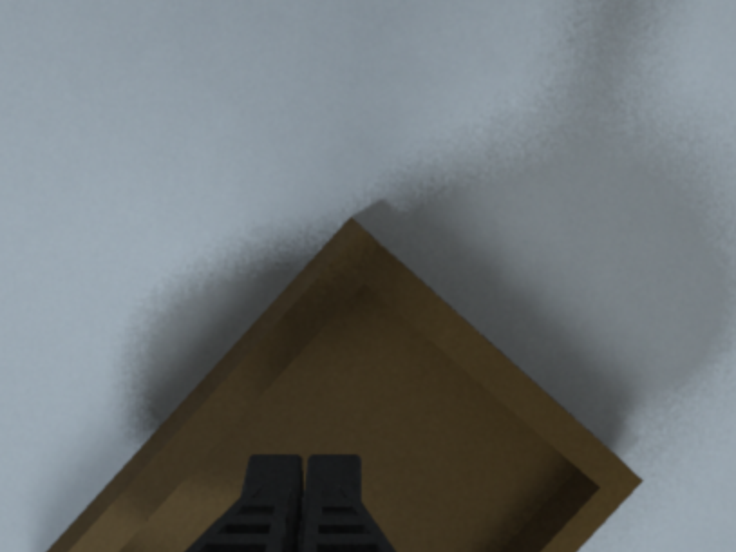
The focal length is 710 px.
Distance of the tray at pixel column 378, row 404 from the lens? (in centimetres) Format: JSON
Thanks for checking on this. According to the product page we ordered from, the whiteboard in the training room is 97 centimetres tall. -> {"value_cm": 15.9}
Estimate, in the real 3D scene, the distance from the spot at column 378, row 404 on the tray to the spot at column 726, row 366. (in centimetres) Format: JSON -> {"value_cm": 9.1}
